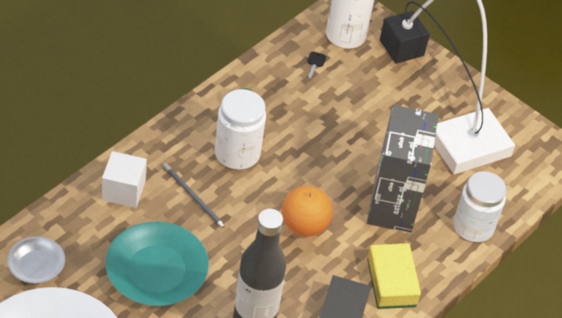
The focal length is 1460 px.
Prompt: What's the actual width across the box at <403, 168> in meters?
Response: 0.07m.

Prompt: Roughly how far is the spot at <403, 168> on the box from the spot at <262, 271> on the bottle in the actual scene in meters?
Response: 0.28m.

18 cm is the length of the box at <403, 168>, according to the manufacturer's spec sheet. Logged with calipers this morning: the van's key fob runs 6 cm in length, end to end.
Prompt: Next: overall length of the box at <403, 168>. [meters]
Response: 0.18m.

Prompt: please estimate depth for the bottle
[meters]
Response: 1.85m.

